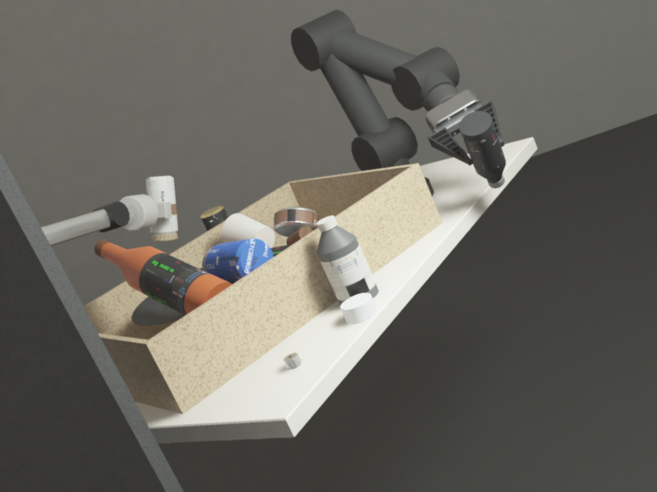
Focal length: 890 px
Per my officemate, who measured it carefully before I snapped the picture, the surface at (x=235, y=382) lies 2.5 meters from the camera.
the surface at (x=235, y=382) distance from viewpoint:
2.5 meters
